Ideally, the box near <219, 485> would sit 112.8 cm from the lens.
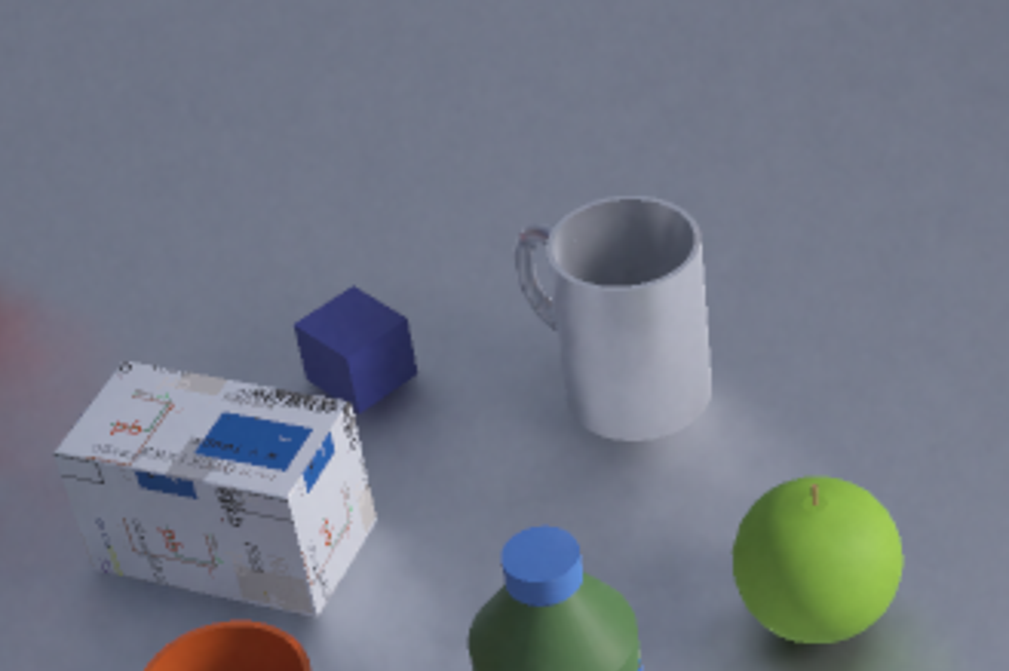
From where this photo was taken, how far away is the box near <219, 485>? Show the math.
Physical size ≈ 14.8 cm
Edges: (56, 451), (374, 518)
Size in the image = √((374 − 56)² + (518 − 451)²) = 325 px
Focal length ≈ 2360 px
Depth = focal length × physical size / size in the image = 2360 × 14.8 / 325 = 107.5 cm
